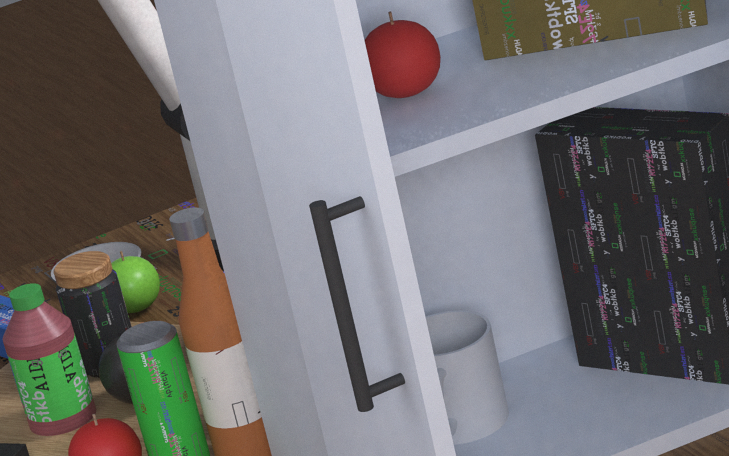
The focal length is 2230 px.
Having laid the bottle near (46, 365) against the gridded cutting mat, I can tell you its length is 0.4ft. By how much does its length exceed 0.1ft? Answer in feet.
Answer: 0.3ft
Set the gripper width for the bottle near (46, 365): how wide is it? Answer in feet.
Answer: About 0.2ft
